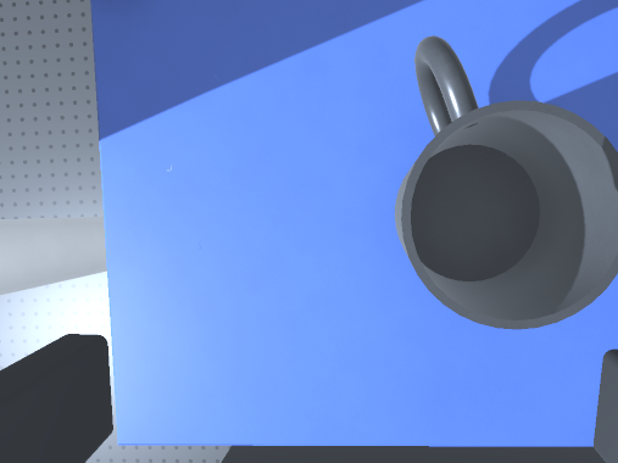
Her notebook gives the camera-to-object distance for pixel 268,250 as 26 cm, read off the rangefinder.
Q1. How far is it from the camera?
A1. 26 cm

